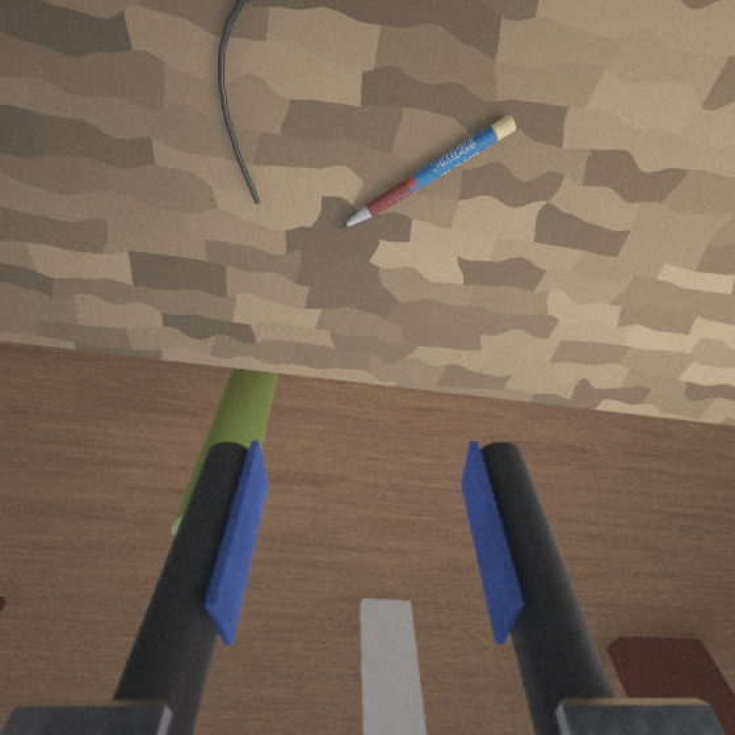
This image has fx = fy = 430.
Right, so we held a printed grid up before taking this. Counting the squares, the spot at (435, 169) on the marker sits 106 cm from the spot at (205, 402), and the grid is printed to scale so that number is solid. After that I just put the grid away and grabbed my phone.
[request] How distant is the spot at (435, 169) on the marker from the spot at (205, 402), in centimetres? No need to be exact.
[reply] 106
